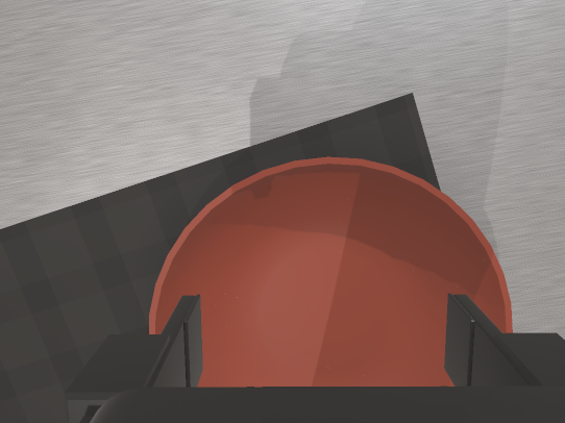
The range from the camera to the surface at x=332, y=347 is 29.2 cm.
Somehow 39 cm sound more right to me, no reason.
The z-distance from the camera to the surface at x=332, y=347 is 29.2 cm.
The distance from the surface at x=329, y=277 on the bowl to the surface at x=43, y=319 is 15.7 cm.
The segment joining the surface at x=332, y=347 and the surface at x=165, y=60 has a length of 17.4 cm.
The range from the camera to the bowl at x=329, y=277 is 28.5 cm.
